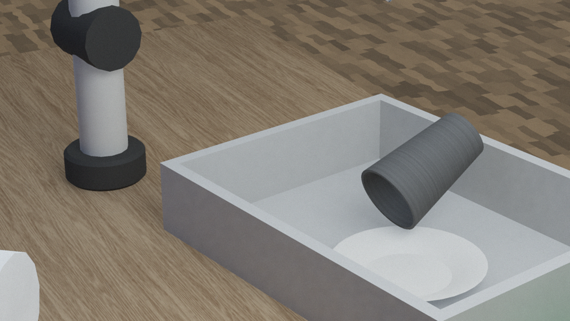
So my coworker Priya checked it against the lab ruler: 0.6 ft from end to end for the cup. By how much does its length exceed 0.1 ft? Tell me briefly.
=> That comes to 0.5 ft.
